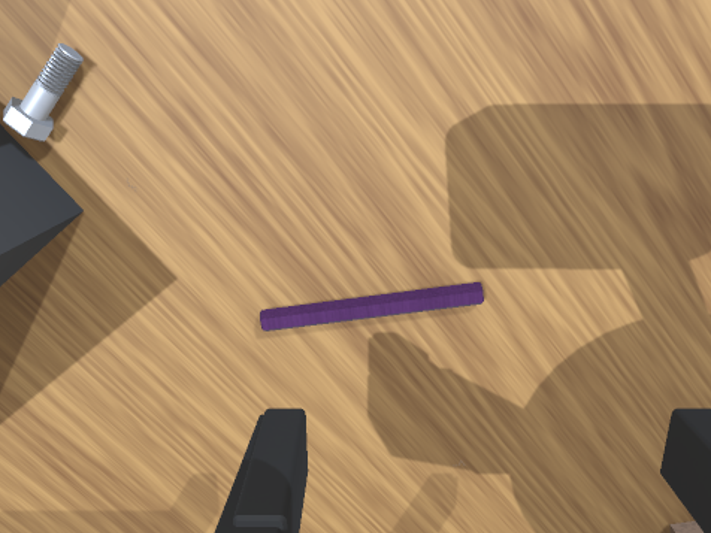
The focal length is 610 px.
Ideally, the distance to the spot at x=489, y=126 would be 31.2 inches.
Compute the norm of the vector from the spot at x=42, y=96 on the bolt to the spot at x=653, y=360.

In the real scene, the spot at x=42, y=96 on the bolt and the spot at x=653, y=360 are separated by 6.6 inches, point to point.

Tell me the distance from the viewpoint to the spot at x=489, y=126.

The distance between the lens and the spot at x=489, y=126 is 5.8 inches.

